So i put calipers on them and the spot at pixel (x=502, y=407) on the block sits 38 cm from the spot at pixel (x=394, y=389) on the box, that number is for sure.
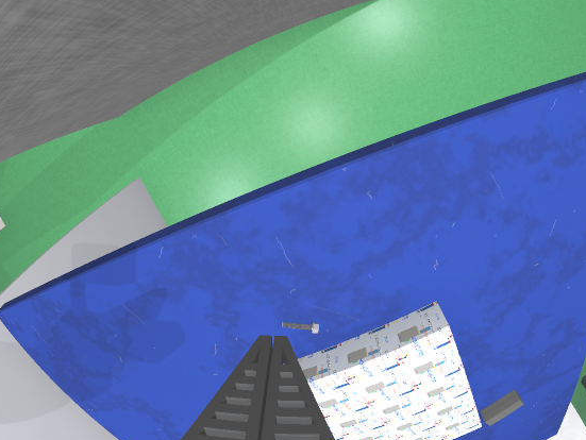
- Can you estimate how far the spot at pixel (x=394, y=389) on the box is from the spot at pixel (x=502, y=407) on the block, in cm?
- 38 centimetres.
